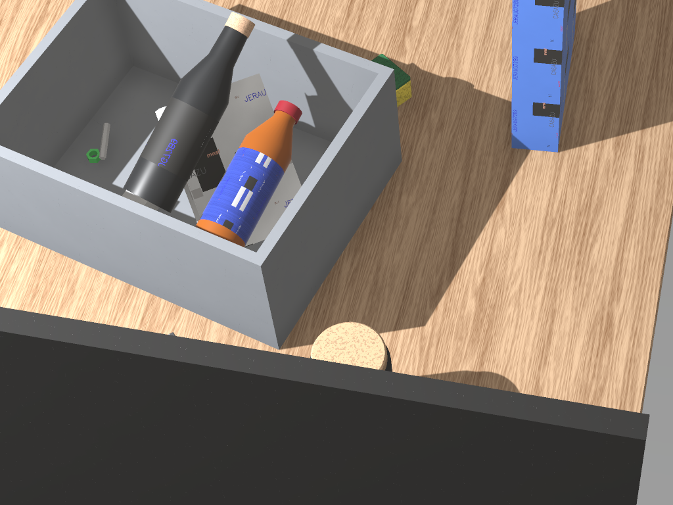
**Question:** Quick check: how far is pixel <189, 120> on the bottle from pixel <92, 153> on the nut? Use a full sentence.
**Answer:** Measured in 3D, the distance from pixel <189, 120> on the bottle to pixel <92, 153> on the nut is 0.28 m.

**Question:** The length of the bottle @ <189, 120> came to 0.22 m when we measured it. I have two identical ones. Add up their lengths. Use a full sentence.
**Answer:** Going by the figure you gave, it's 0.44 m.

